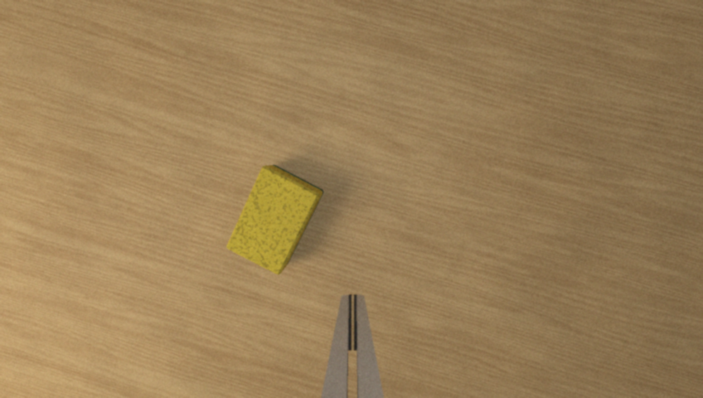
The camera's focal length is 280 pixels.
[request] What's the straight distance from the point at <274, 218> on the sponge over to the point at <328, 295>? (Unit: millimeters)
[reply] The 3D distance between the point at <274, 218> on the sponge and the point at <328, 295> comes to 99mm.
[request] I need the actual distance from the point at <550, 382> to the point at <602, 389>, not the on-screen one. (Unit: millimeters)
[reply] In the real scene, the point at <550, 382> and the point at <602, 389> are separated by 49mm, point to point.
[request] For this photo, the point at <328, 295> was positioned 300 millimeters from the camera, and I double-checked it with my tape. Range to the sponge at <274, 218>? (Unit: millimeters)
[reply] In camera coordinates, the sponge at <274, 218> has a depth of 261mm.
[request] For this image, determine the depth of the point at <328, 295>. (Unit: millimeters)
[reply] Relative to the camera, the point at <328, 295> sits at a depth of 300mm.
